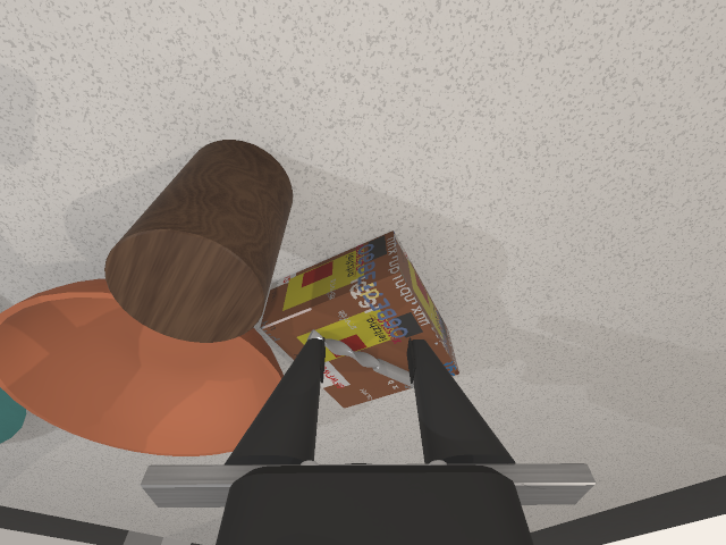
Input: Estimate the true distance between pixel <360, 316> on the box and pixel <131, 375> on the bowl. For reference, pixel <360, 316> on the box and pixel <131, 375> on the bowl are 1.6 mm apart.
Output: I think there's been a mix-up: it looks like 168 mm, not 1.6 mm.
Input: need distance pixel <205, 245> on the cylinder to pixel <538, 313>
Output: 191 mm
